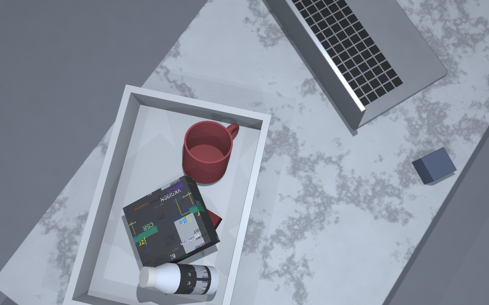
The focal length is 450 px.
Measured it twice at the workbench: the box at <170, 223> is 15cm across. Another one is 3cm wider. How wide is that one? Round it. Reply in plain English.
Going by the figure you gave, it's 18cm.
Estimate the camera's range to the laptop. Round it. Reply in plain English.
The range from the camera to the laptop is 104cm.
